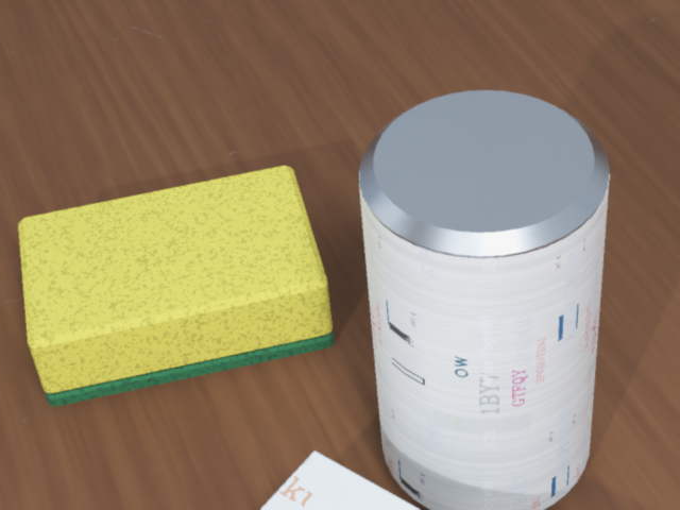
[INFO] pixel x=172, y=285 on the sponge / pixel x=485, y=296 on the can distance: 14.7 centimetres
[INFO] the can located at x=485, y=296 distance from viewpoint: 36.5 centimetres
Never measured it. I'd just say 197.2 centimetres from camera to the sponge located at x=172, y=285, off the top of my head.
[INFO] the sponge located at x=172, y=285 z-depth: 47.8 centimetres
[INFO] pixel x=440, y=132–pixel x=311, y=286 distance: 10.6 centimetres
